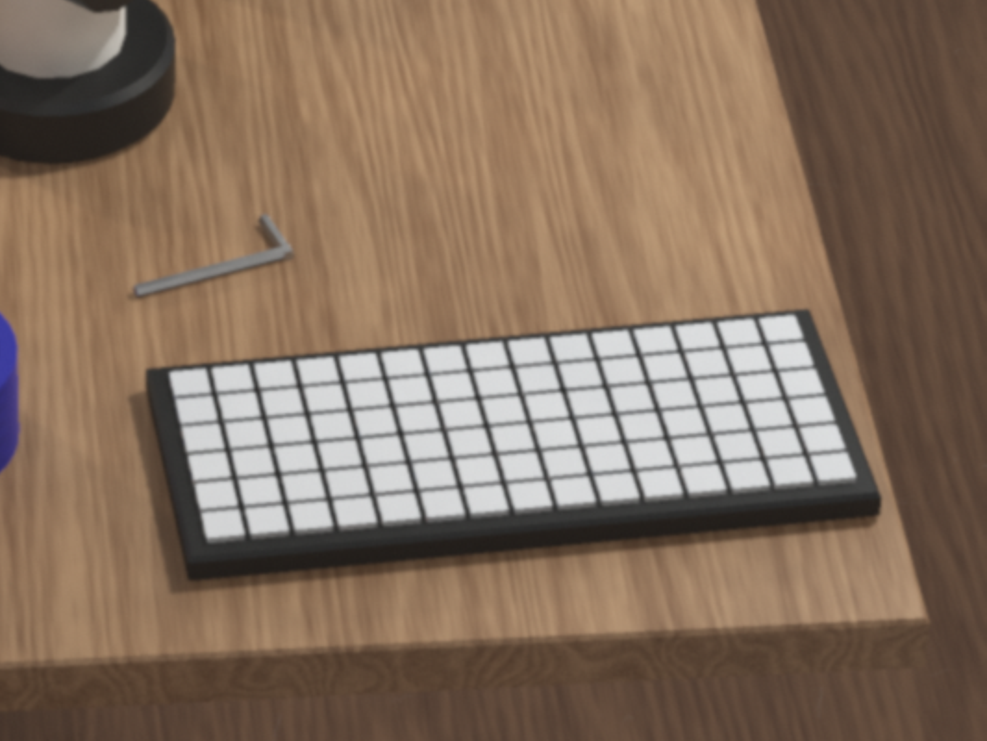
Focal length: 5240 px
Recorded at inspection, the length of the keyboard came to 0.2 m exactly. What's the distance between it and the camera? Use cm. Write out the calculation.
Real span = 20.0 cm (given)
Edges: (164, 475), (847, 410)
Span in pixels = sqrt((847 - 164)^2 + (475 - 410)^2) = 686 px
Depth = focal length * real span / span in pixels = 5240 * 20.0 / 686 = 152.8 cm
